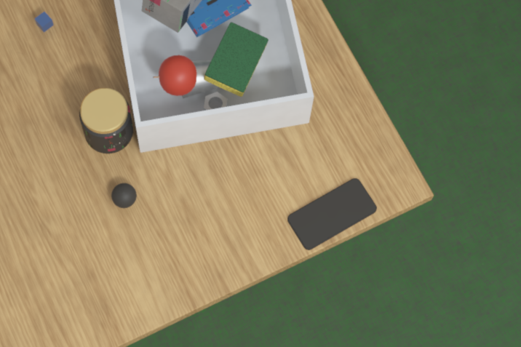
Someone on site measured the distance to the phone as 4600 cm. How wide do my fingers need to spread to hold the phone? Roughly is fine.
7 cm
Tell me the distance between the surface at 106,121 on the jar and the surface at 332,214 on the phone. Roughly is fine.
41 cm
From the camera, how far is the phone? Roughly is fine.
I think there's been a mix-up: it looks like 207 cm, not 4600 cm.
